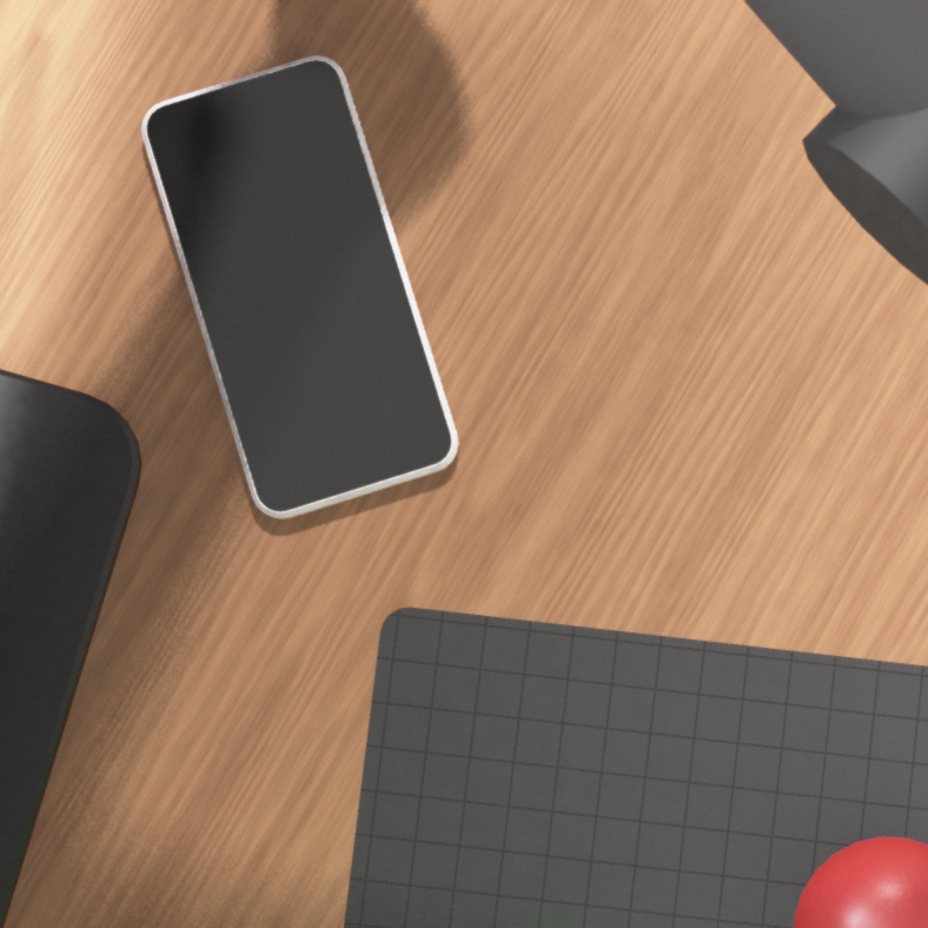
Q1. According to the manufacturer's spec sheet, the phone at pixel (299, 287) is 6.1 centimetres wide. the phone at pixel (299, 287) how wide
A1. 6.1 centimetres

